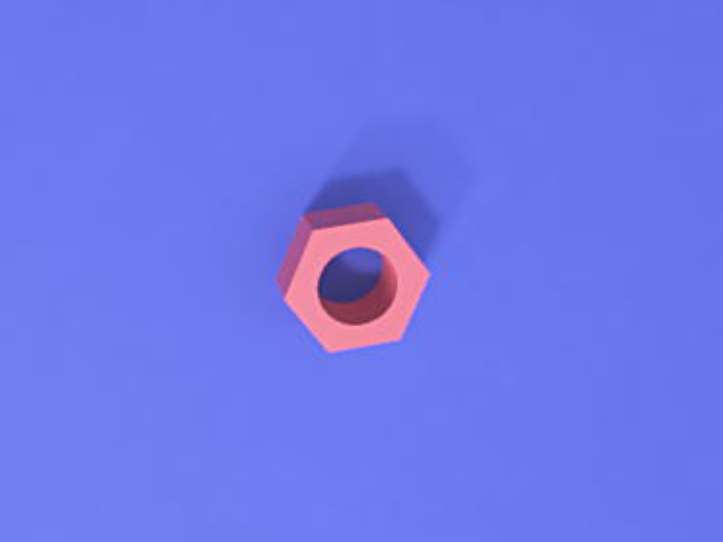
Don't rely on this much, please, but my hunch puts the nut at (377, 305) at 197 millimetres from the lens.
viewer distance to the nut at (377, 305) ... 206 millimetres.
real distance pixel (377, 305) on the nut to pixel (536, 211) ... 41 millimetres.
